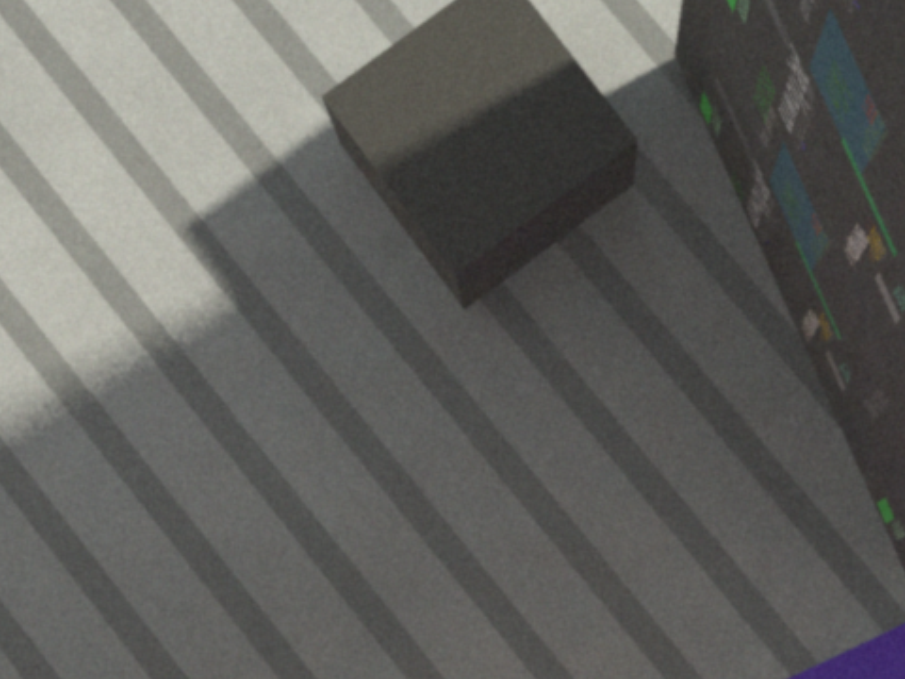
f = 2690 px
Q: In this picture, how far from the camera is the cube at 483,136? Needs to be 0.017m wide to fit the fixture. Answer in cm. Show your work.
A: True size ≈ 2.8 cm
Edge pixels: (388, 206), (579, 65)
Size in the image = √((579 - 388)² + (206 - 65)²) = 237 px
Distance = focal length × true size / size in the image = 2690 × 2.8 / 237 = 31.8 cm
